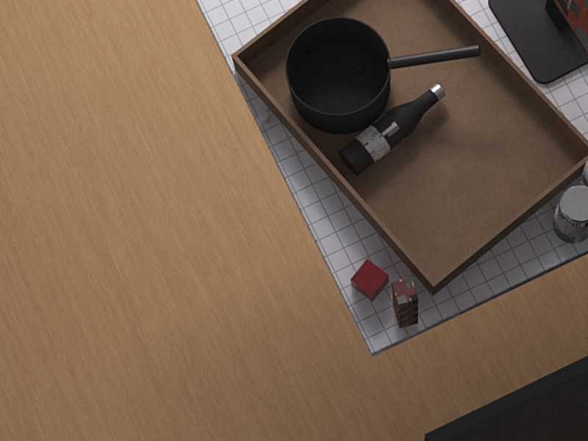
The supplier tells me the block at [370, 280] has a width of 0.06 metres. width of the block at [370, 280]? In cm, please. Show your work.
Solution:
Actual span ≈ 6.0 cm (from the question)
No estimate is needed, so the answer is 6.0 cm.
